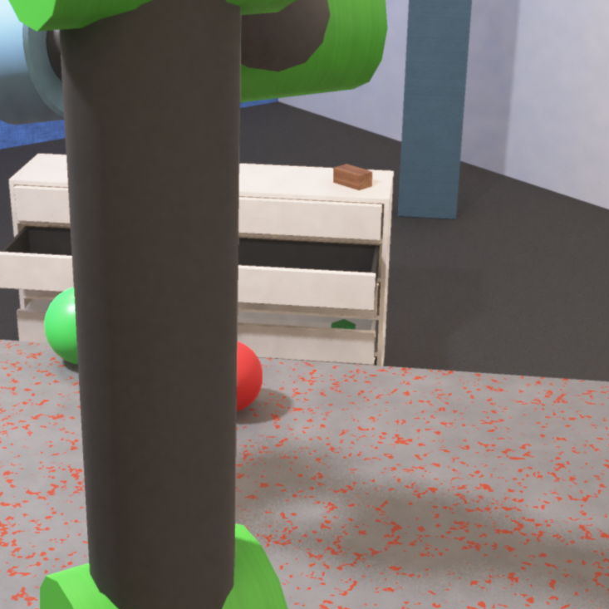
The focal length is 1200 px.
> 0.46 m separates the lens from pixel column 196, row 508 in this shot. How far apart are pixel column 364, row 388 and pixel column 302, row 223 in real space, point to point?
1.315 m
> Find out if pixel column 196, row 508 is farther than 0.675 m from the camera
no
